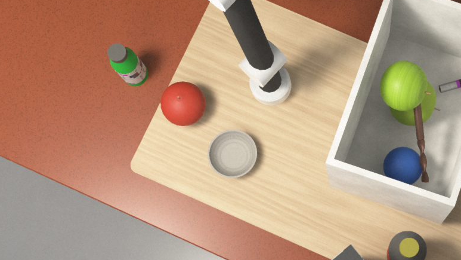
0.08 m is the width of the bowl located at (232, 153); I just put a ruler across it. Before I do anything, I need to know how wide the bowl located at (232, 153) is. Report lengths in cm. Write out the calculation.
Real span ≈ 8.0 cm (from the question)
So the width is 8.0 cm.
